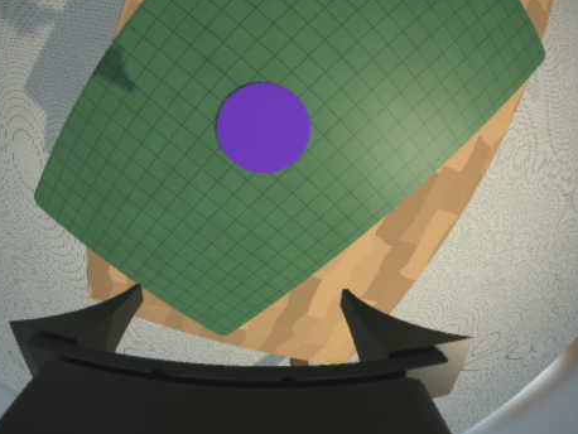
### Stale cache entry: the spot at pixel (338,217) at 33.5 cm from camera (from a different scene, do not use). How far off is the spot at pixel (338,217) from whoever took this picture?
39.2 cm.

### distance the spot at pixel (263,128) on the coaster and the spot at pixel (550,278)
260.5 cm.

